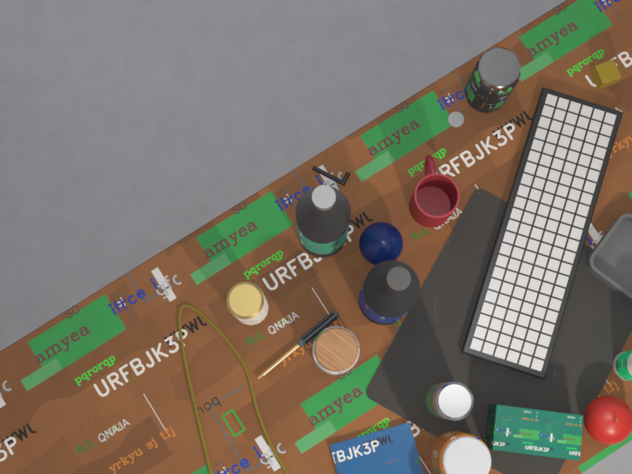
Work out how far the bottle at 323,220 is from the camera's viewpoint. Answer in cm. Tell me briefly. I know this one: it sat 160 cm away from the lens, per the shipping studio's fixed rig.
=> 160 cm.
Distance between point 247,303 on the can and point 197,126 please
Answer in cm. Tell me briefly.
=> It comes to 104 cm.
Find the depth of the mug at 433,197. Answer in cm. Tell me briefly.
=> It's 188 cm away.
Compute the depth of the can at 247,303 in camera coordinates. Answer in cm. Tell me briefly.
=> 169 cm.
